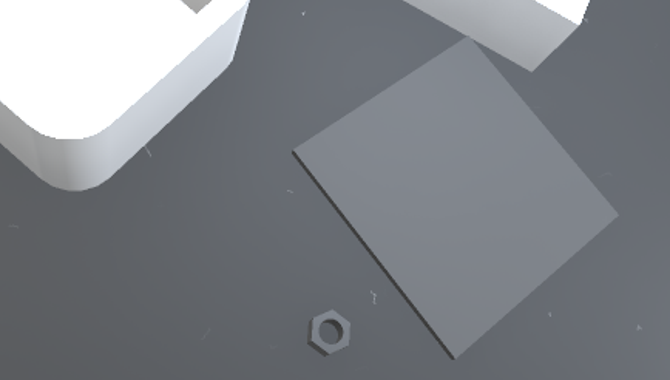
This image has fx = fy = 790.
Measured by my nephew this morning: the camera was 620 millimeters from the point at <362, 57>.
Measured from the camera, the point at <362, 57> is 620 millimeters away.
